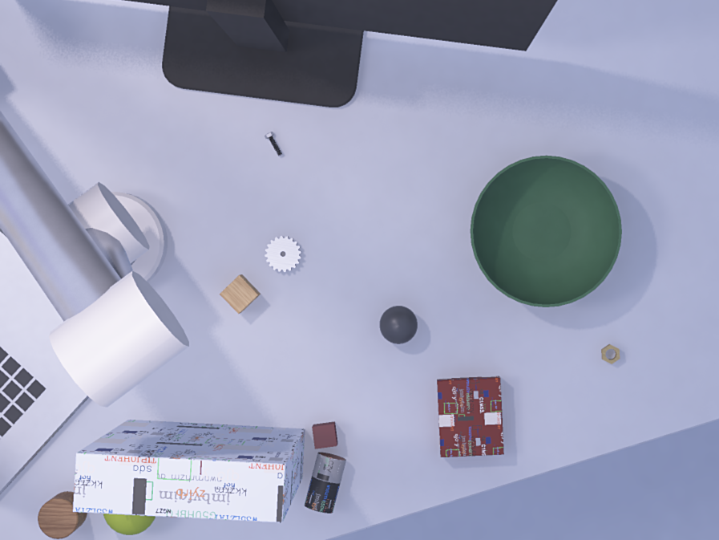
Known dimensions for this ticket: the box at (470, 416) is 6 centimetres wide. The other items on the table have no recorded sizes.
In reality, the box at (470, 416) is 6 centimetres wide.
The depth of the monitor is 128 centimetres.
